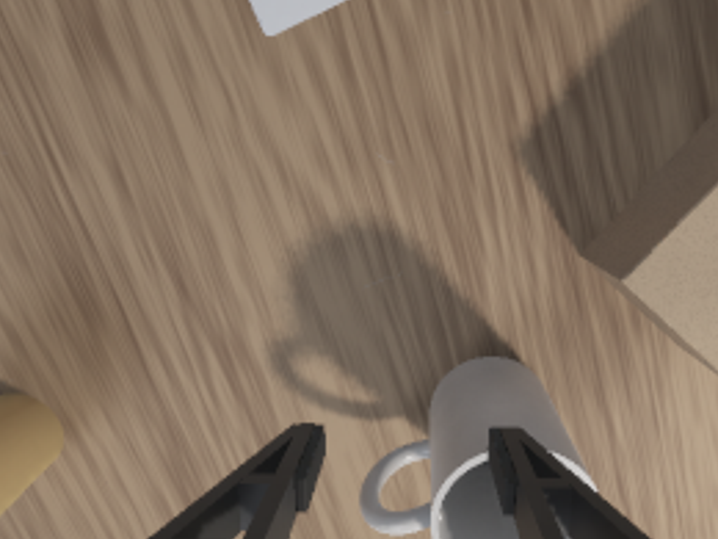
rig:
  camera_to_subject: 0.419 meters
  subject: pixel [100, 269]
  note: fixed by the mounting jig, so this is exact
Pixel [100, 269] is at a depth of 0.419 meters.
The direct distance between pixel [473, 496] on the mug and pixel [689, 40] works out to 0.321 meters.
